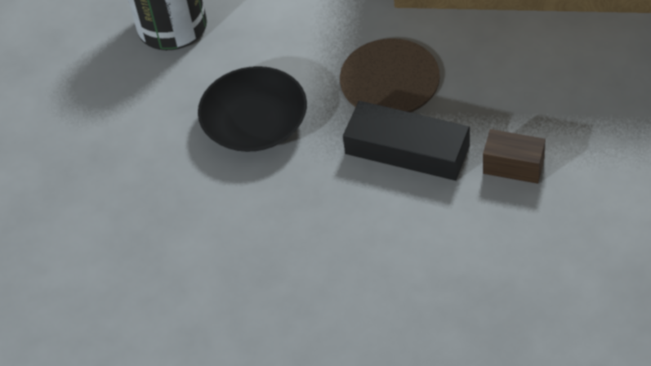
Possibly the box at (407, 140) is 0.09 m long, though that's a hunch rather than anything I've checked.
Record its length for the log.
0.12 m.
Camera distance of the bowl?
1.45 m.
